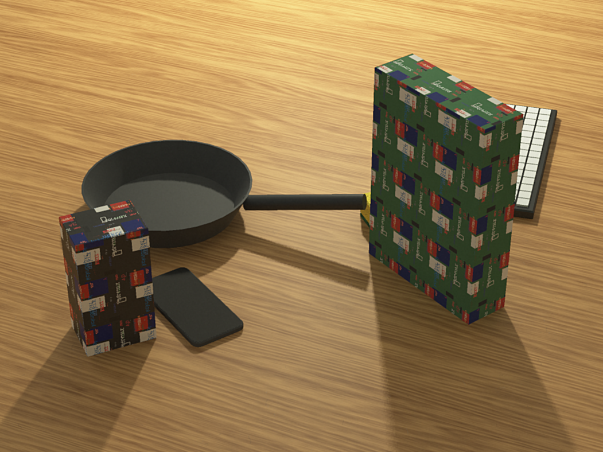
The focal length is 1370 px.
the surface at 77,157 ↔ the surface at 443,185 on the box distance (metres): 0.65
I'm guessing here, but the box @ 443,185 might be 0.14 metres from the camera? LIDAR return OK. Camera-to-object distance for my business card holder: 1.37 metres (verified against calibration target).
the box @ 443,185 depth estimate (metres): 1.67
